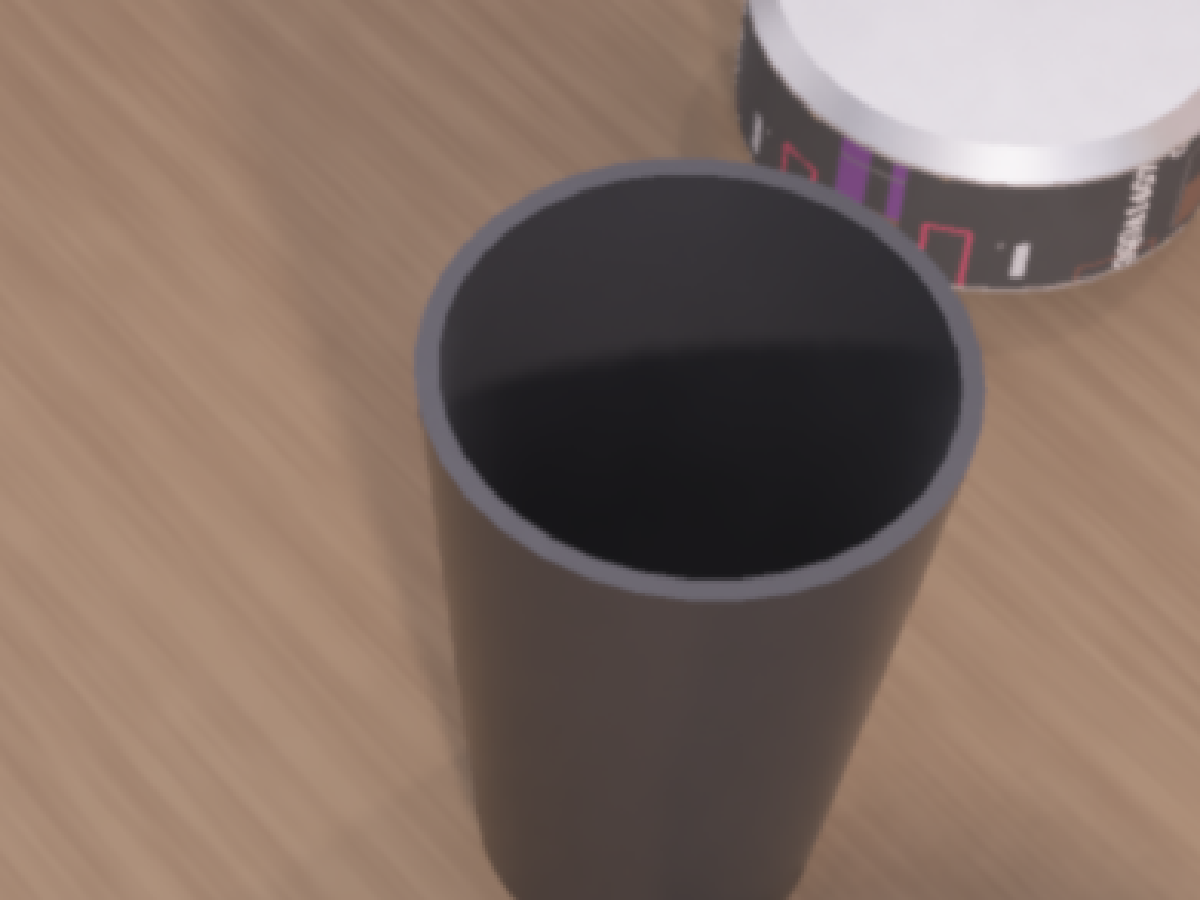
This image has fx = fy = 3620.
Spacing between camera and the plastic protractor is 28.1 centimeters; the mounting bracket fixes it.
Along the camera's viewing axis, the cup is 52.2 centimeters out.
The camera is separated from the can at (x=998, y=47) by 59.6 centimeters.
